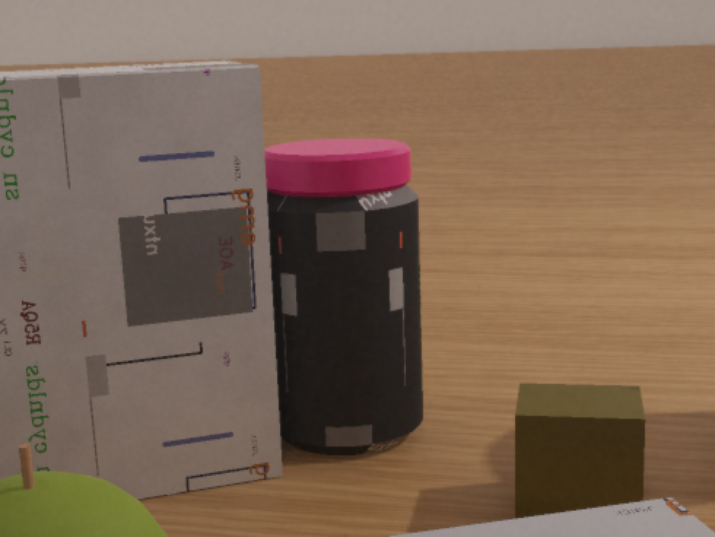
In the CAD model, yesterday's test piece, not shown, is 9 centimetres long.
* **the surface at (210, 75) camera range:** 36.7 centimetres
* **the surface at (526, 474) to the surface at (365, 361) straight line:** 7.9 centimetres
